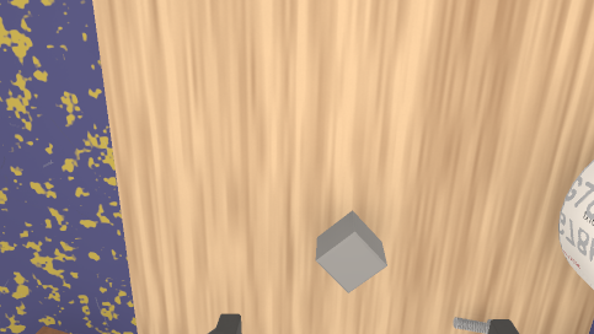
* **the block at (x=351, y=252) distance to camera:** 0.151 m
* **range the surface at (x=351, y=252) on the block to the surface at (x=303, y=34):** 0.083 m
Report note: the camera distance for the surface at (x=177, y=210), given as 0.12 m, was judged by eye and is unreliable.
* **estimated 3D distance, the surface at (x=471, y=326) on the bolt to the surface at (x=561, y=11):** 0.134 m
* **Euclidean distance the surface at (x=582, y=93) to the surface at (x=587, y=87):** 0.003 m
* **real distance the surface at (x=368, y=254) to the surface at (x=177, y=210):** 0.082 m
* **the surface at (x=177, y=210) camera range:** 0.173 m
